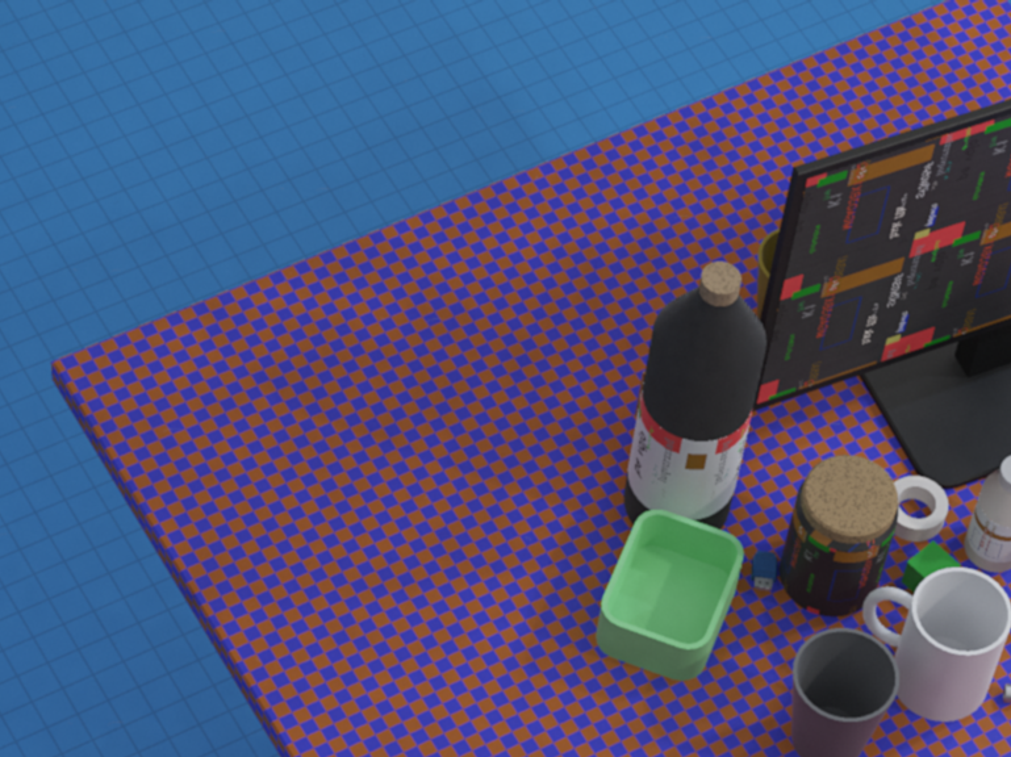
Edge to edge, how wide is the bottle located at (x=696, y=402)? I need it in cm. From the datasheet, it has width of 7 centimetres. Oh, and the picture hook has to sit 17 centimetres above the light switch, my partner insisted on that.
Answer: 7 centimetres
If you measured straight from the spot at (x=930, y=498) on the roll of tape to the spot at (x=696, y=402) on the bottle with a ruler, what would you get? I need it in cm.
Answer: roughly 24 centimetres
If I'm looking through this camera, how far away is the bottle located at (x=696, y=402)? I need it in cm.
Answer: roughly 226 centimetres
